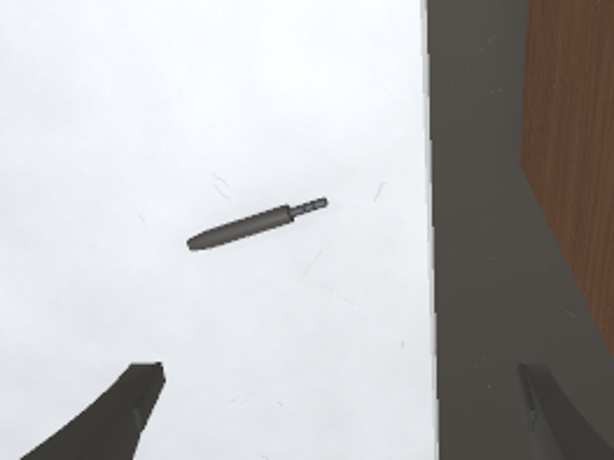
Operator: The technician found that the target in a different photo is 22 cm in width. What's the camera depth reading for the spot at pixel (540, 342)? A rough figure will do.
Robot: approximately 137 cm
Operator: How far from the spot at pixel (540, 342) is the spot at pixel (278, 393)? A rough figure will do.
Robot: approximately 122 cm
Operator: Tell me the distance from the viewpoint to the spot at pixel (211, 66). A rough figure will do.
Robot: approximately 22 cm
